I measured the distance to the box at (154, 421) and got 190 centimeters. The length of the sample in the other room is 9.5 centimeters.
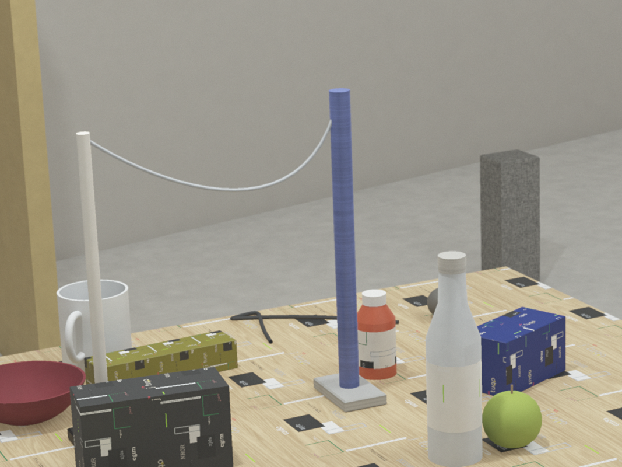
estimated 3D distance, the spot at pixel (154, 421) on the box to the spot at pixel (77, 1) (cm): 353
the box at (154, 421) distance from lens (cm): 190
